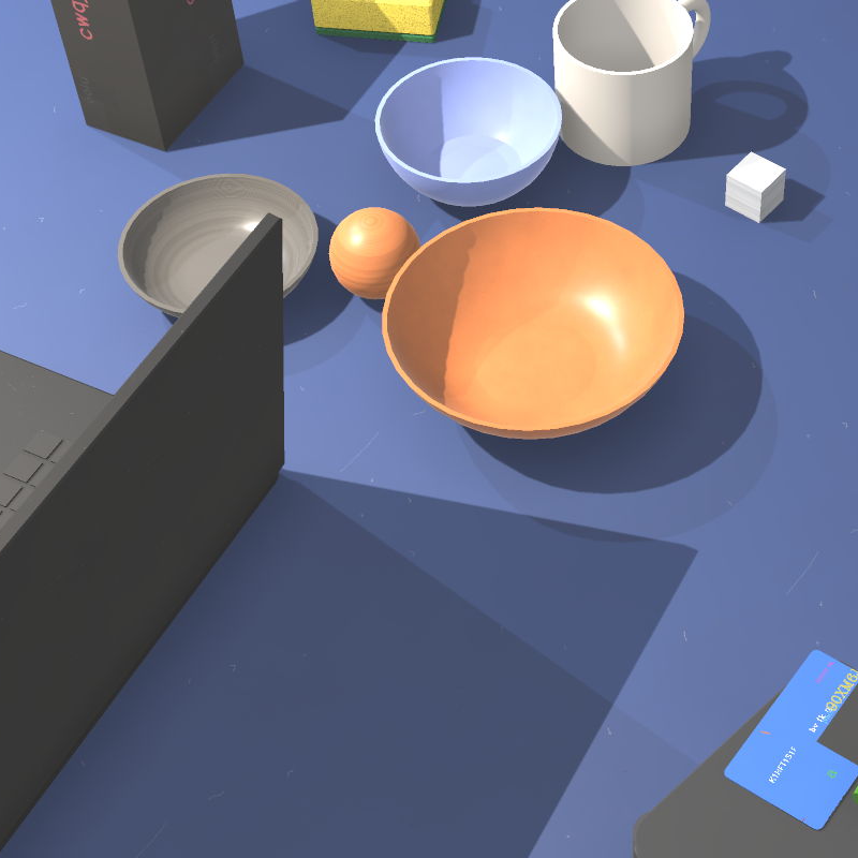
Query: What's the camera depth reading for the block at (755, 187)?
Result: ~1.232 meters
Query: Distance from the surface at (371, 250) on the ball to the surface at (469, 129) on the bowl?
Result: ~0.168 meters
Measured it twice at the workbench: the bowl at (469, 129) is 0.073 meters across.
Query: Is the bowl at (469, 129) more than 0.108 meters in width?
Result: No
